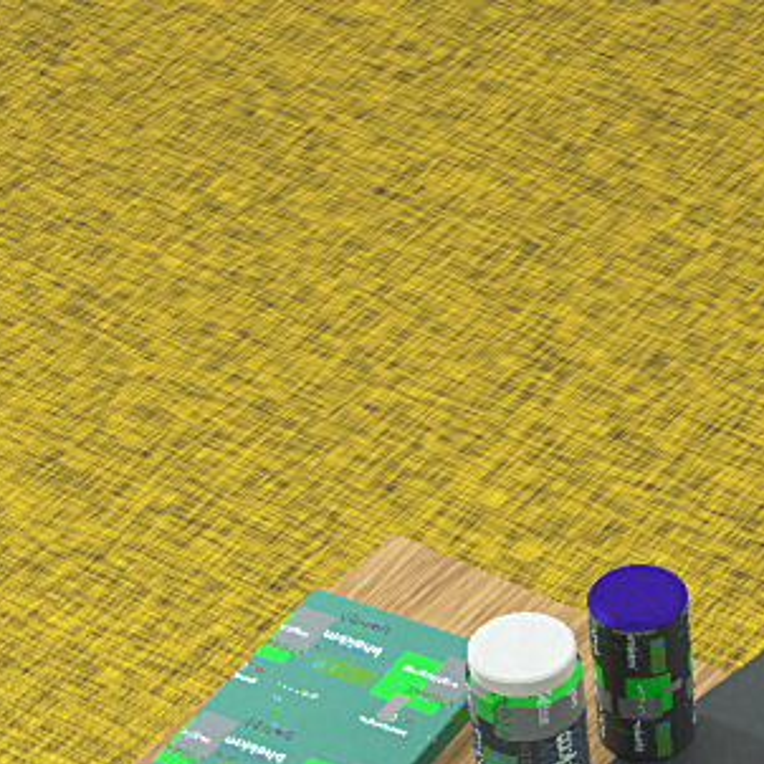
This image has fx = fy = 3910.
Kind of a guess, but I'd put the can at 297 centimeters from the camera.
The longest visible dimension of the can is 13 centimeters.
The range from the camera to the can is 253 centimeters.
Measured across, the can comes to 6 centimeters.
